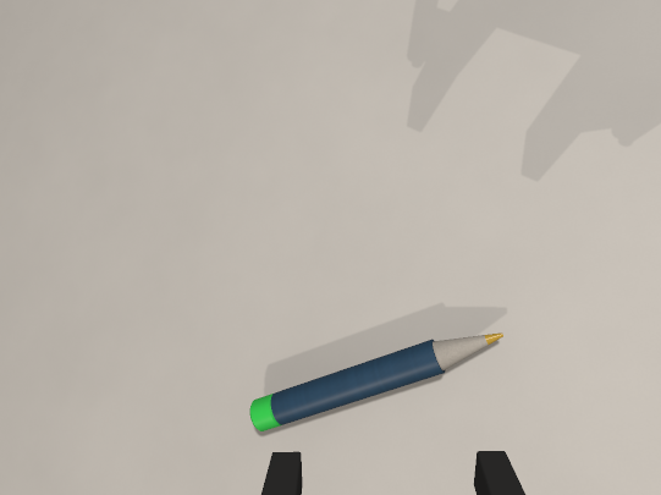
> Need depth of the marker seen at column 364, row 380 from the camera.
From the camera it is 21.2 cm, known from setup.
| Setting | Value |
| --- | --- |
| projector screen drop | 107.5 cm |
21.2 cm
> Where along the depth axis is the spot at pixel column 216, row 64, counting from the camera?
About 30.5 cm
